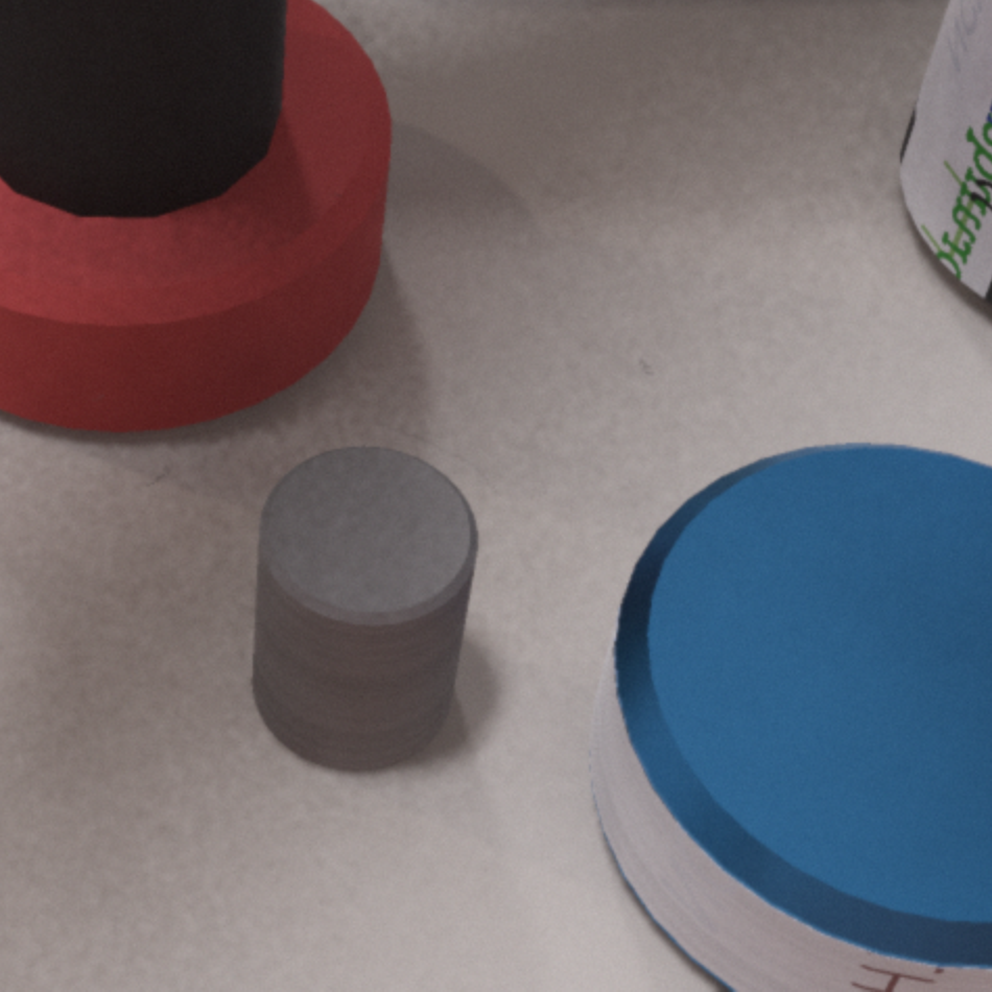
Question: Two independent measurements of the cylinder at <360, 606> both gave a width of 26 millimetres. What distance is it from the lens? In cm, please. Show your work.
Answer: True size = 2.6 cm (your figure)
Endpoints: (255, 603), (466, 613)
Size in the image = sqrt((466 - 255)^2 + (613 - 603)^2) = 211 px
Focal length ≈ 2330 px
Distance from the camera = focal length * true size / size in the image = 2330 * 2.6 / 211 = 28.7 cm
